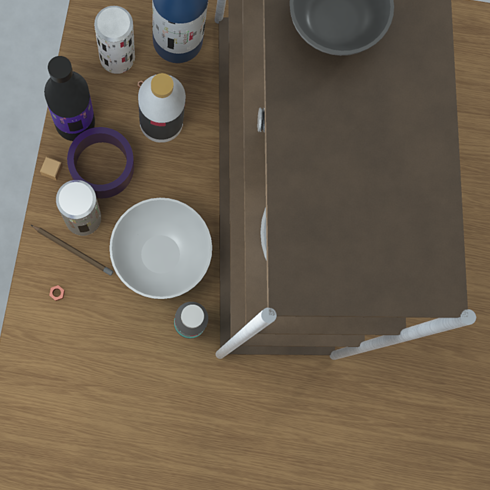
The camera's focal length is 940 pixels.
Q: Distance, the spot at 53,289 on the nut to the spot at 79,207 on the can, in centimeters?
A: 16cm
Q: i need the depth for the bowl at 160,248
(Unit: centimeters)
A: 137cm
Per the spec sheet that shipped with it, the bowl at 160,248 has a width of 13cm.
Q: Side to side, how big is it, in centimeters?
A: 13cm
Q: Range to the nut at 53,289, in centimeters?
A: 123cm
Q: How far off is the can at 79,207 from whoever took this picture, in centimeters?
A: 114cm
